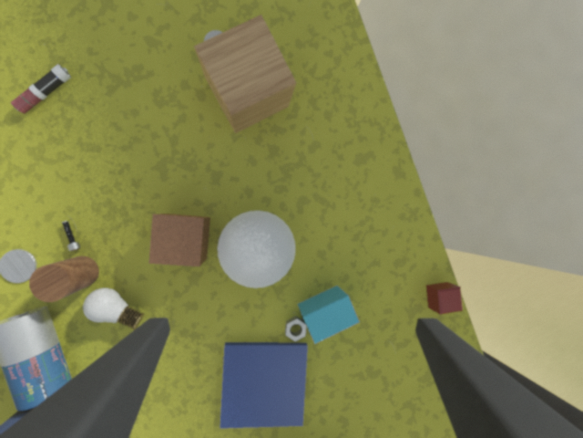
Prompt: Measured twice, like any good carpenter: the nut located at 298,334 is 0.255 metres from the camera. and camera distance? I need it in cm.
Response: 25.5 centimeters

